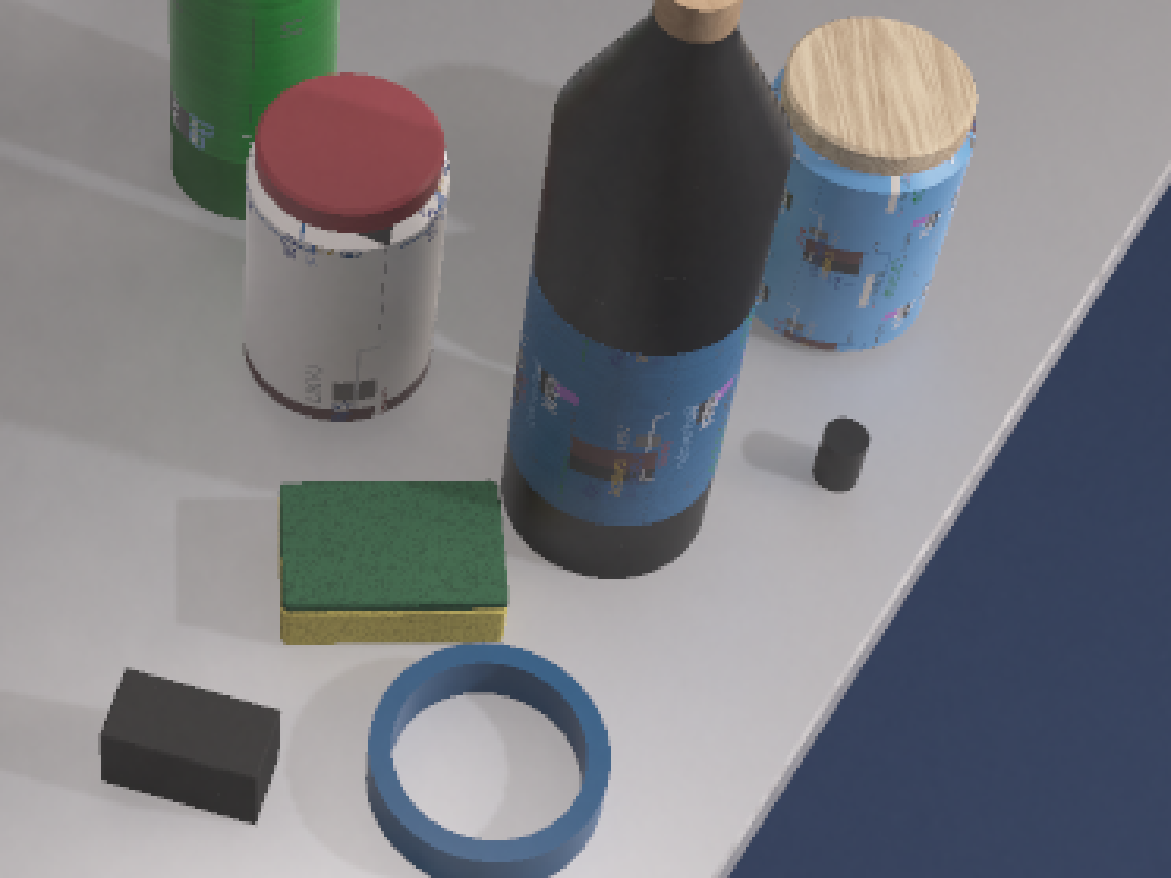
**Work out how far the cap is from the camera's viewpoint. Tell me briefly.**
It's 44.5 inches away.

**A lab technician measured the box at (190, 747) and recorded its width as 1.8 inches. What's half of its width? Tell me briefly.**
Going by the figure you gave, it's 0.9 inches.

